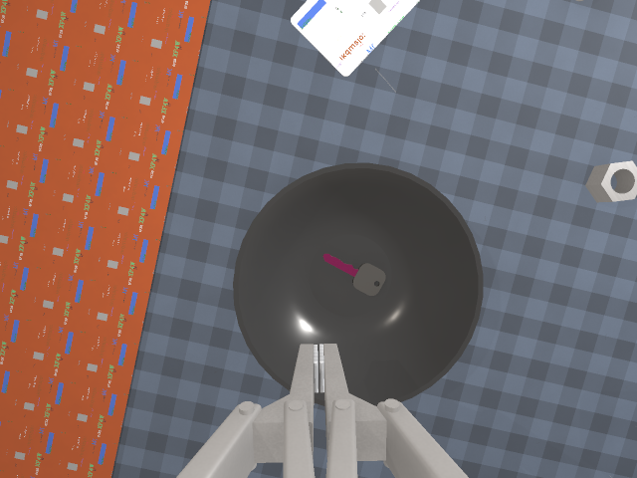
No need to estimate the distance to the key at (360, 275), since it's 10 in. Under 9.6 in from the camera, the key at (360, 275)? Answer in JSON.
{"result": false}
